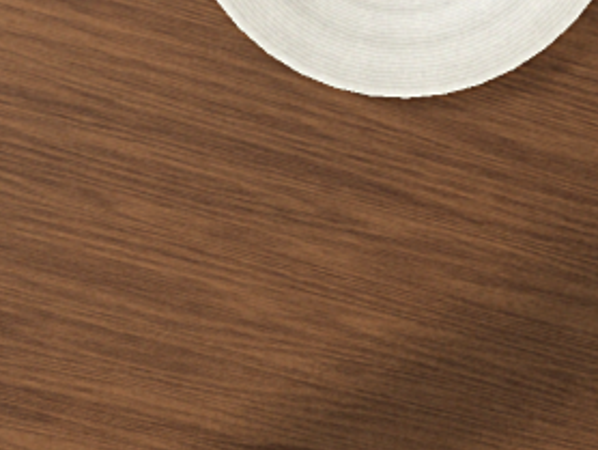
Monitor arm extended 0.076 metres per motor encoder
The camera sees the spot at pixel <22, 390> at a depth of 0.515 metres.
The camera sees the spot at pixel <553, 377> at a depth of 0.501 metres.
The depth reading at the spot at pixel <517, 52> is 0.406 metres.
